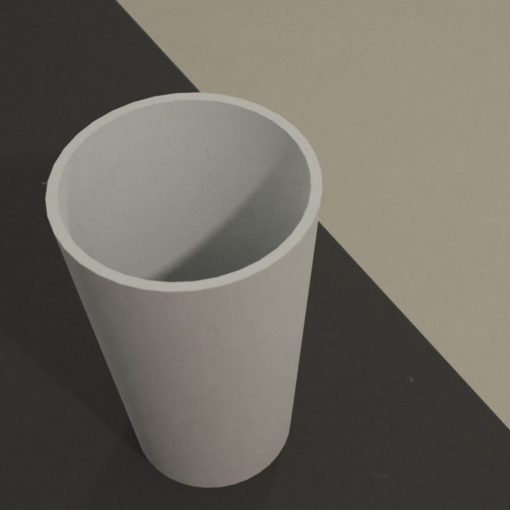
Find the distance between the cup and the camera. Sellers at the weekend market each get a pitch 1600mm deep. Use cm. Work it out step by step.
Real size: about 6.7 cm
Edge pixels: (93, 330), (315, 239)
Size in pixels = sqrt((315 - 93)^2 + (330 - 239)^2) = 240 px
Focal length: about 1250 px
Distance from the camera = focal length * real size / size in pixels = 1250 * 6.7 / 240 = 34.9 cm
